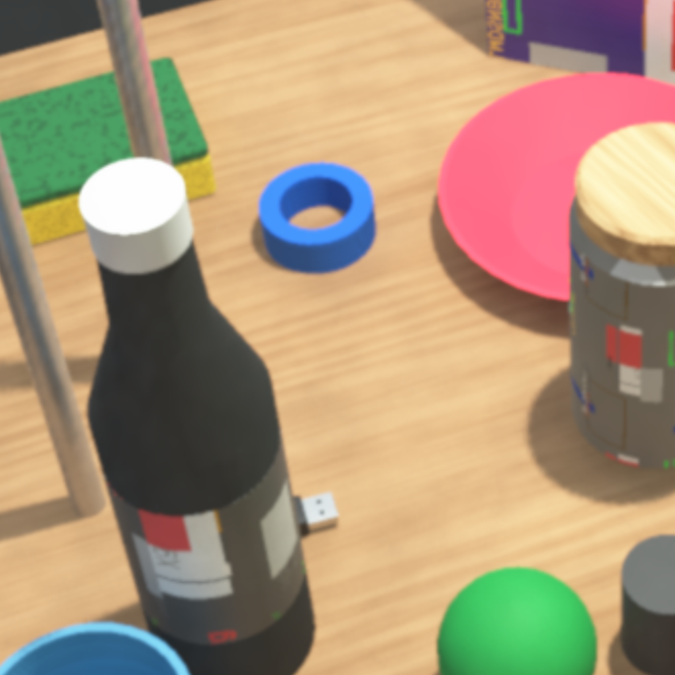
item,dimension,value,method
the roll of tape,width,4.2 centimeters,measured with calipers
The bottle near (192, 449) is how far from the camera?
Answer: Roughly 54.1 centimeters.
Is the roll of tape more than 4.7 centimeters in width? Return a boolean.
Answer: False
